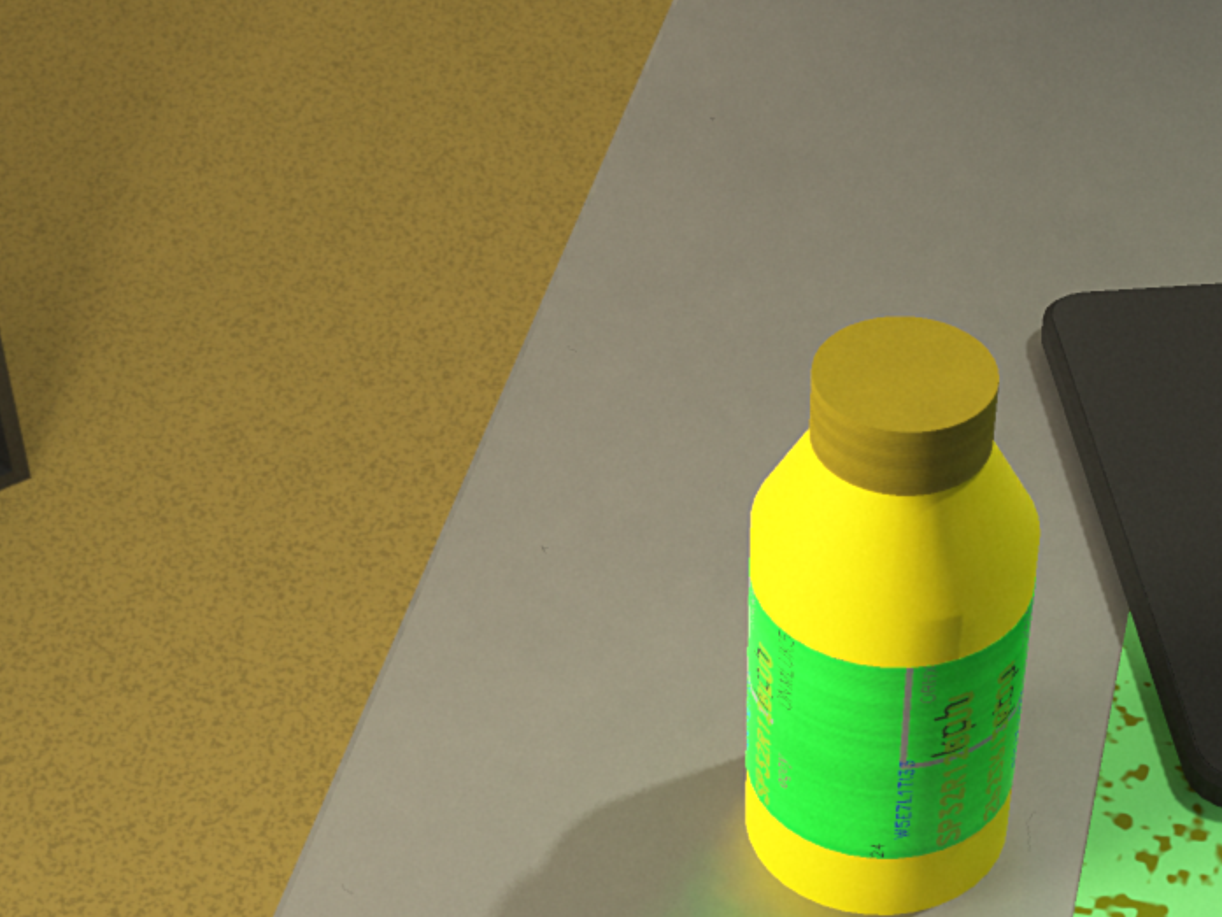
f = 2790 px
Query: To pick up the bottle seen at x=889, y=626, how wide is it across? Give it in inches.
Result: Approximately 1.8 inches.
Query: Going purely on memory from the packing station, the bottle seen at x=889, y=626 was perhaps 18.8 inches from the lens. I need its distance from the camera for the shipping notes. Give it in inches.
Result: Approximately 17.7 inches.
